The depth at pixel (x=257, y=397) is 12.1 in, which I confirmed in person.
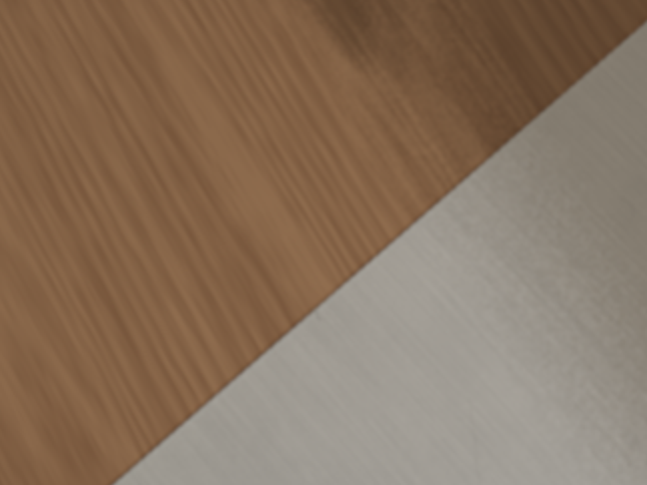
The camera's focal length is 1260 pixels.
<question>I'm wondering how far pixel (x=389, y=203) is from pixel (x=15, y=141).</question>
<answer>3.9 in.</answer>
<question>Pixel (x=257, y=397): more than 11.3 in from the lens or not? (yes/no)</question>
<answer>Yes.</answer>
